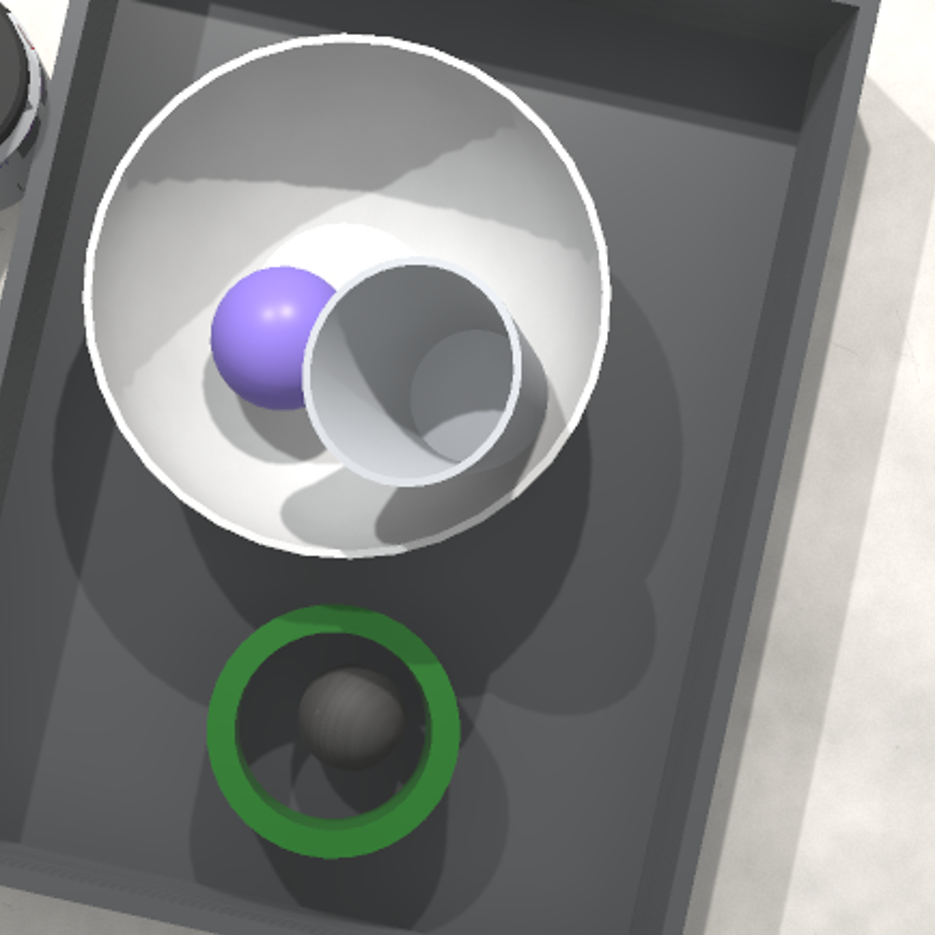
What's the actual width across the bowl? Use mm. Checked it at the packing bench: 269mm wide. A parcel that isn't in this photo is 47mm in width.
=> 269mm wide.
